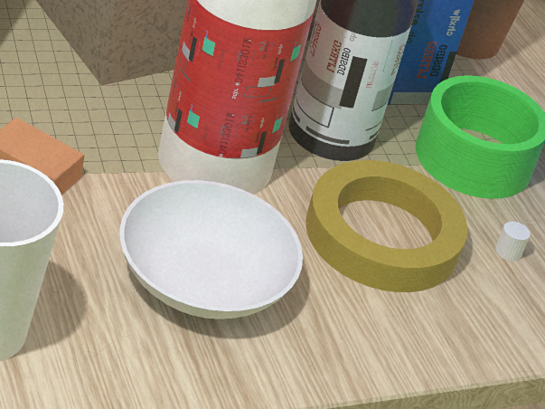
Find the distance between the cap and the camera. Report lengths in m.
Roughly 1.048 m
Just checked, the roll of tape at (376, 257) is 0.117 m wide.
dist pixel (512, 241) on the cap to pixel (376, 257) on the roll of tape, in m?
Roughly 0.121 m
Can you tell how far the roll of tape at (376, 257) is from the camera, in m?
Roughly 1.067 m
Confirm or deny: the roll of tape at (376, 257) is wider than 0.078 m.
Yes
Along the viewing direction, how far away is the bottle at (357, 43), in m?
Roughly 1.126 m
